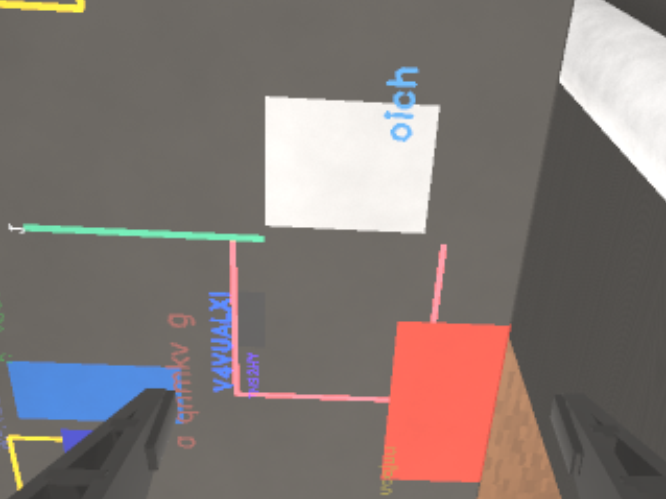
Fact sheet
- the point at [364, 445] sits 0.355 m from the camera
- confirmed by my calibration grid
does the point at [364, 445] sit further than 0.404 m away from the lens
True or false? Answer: false
